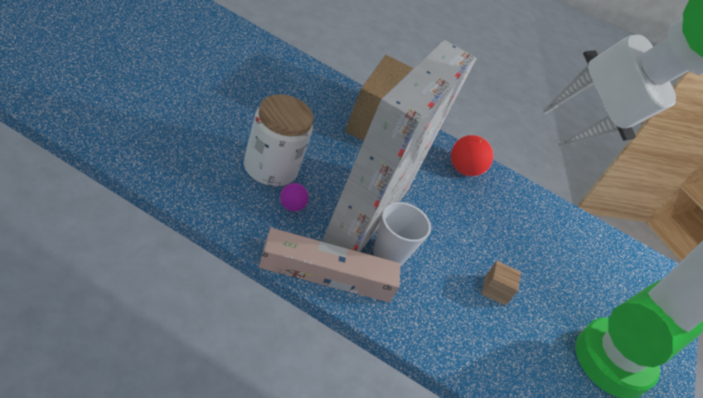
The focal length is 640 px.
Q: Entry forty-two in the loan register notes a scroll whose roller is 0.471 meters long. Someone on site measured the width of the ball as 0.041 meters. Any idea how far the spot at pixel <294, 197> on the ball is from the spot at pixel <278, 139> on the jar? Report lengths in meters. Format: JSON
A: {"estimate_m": 0.09}
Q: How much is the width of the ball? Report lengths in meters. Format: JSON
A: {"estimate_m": 0.041}
